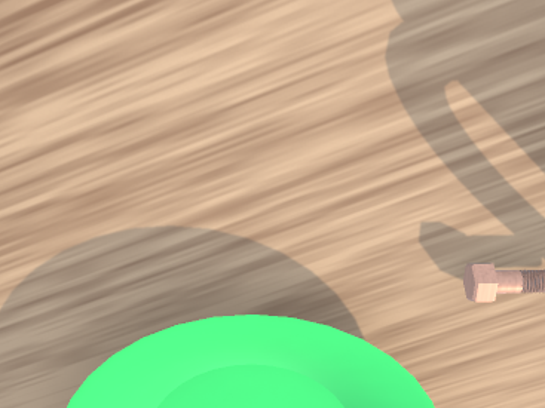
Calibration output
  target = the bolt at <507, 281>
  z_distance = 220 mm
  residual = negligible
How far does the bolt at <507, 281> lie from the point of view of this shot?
220 mm
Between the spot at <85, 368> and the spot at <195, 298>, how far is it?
53 mm
